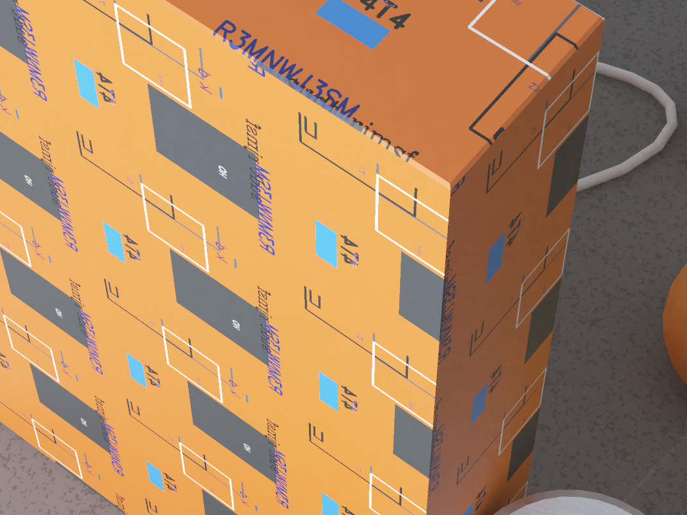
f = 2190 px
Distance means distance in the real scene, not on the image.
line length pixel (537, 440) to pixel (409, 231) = 313 mm
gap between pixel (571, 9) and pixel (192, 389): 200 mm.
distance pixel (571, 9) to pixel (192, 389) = 200 mm
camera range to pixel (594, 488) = 743 mm
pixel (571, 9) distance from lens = 449 mm
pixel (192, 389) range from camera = 606 mm
